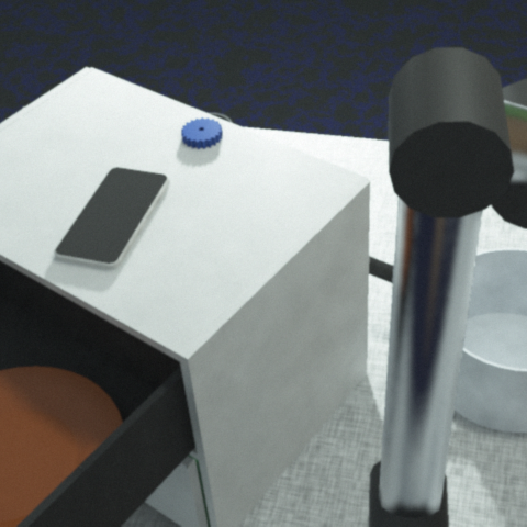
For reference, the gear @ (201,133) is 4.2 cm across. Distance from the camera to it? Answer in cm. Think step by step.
Real span ≈ 4.2 cm (your figure)
Edges: (181, 133), (222, 133)
Span in the image = 222 − 181 = 41 px
Focal length ≈ 960 px
Depth = focal length × real span / span in the image = 960 × 4.2 / 41 = 98.3 cm
